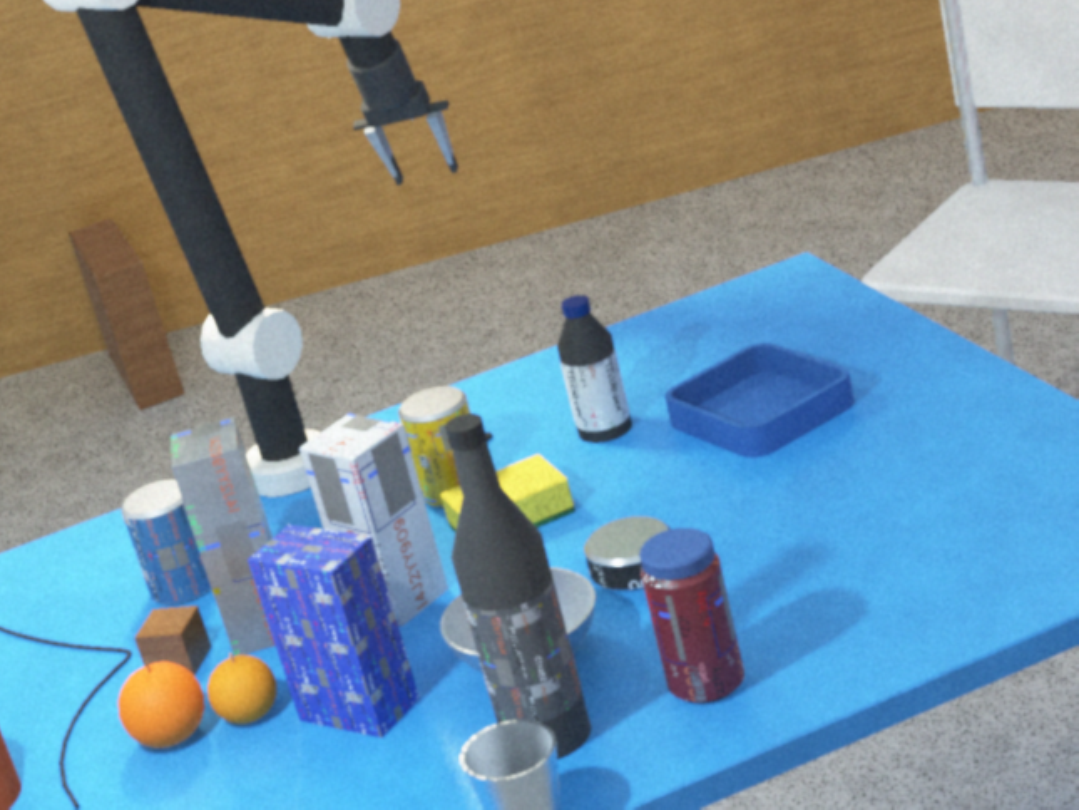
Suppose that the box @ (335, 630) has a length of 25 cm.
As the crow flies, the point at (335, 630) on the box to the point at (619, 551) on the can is 40 cm.
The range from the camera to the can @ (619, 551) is 248 cm.
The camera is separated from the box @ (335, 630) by 228 cm.
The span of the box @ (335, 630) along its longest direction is 25 cm.
